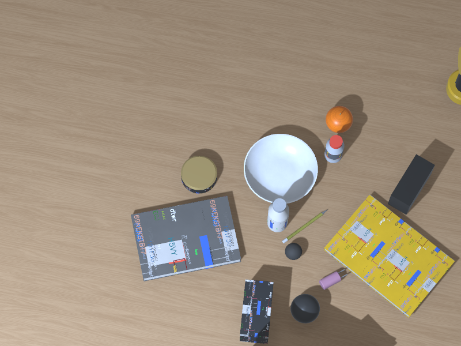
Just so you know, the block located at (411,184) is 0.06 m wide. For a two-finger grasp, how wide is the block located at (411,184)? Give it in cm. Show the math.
Actual size = 6.0 cm, as given
So the width is 6.0 cm.
